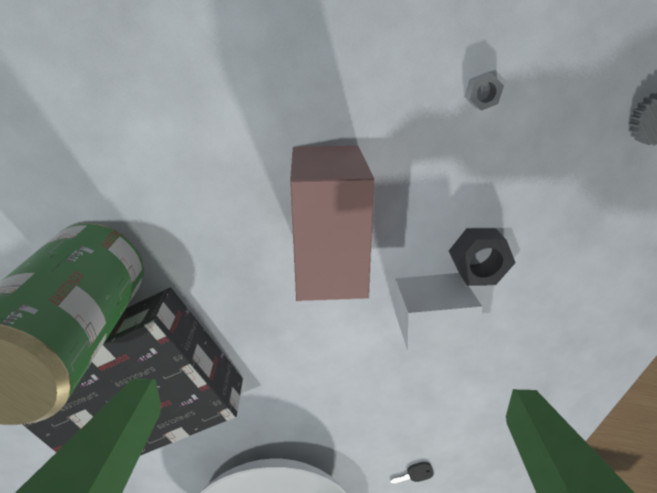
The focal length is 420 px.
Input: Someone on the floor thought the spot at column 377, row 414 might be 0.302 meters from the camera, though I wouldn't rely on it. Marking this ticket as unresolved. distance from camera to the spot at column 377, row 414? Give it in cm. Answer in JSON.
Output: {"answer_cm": 40.5}
